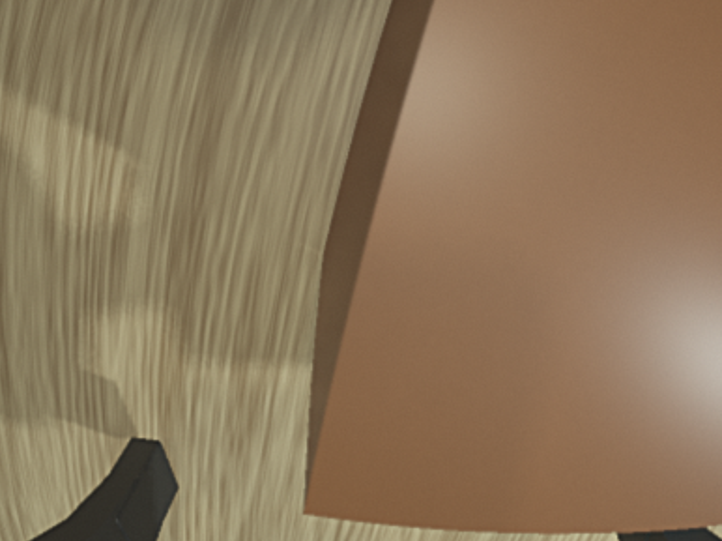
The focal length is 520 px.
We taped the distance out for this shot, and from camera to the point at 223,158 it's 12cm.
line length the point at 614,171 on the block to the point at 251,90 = 9.8cm
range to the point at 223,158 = 12cm
